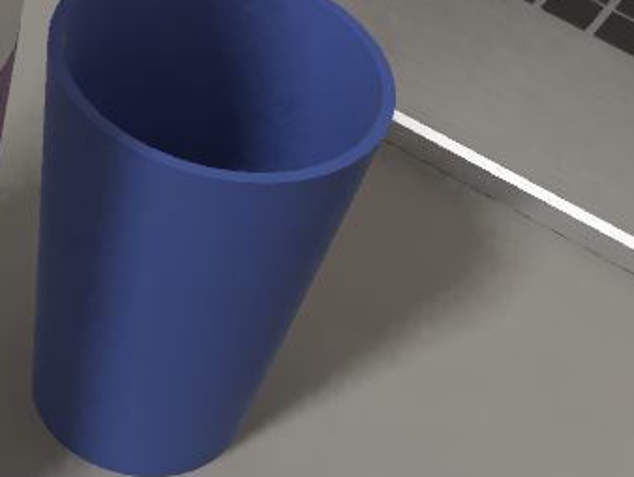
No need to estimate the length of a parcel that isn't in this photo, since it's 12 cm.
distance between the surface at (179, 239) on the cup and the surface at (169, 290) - 1.7 cm.
